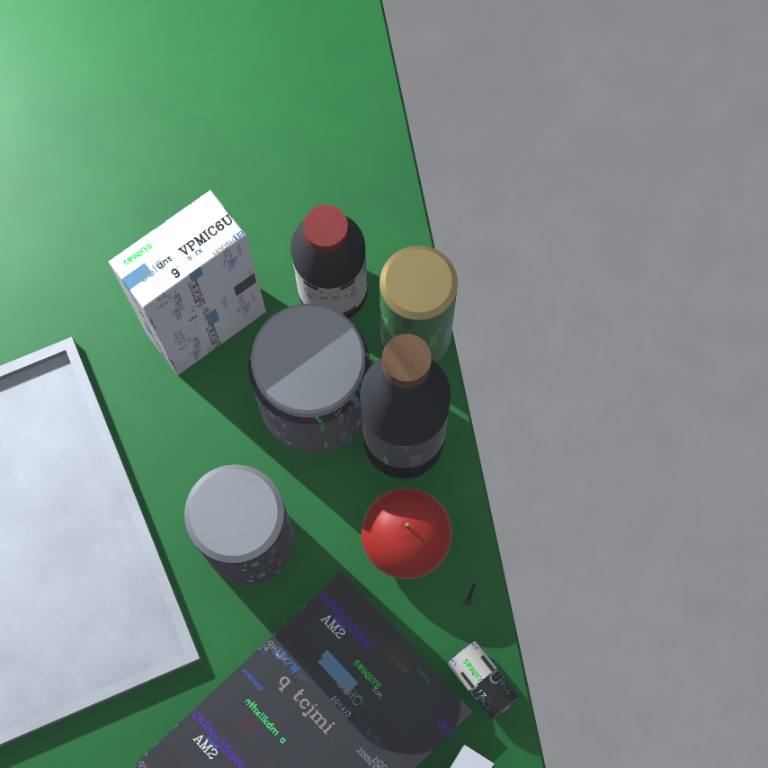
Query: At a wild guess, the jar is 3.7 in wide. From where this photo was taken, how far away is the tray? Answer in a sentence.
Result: Relative to the camera, the tray sits at a depth of 46.3 in.
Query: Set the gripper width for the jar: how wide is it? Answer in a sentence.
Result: The true width of the jar is 3 in.
